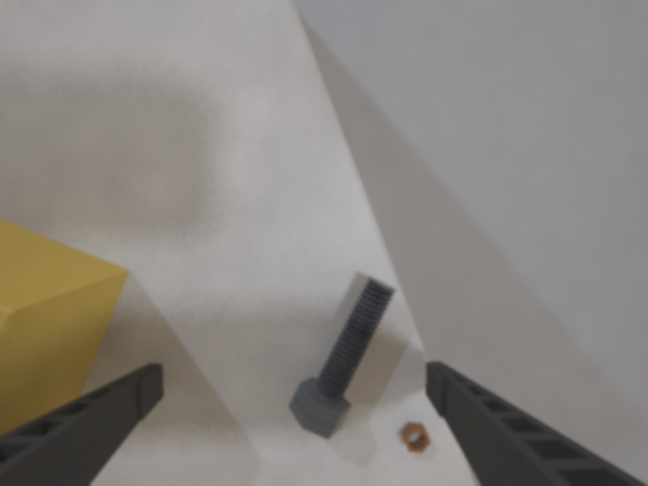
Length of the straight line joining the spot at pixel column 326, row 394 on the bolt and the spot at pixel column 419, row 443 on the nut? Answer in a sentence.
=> The Euclidean distance from the spot at pixel column 326, row 394 on the bolt to the spot at pixel column 419, row 443 on the nut measures 4.9 cm.
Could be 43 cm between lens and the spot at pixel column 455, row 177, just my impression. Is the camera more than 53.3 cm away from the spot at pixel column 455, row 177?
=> Yes
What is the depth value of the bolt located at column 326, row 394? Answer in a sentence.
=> In camera coordinates, the bolt located at column 326, row 394 has a depth of 13 cm.
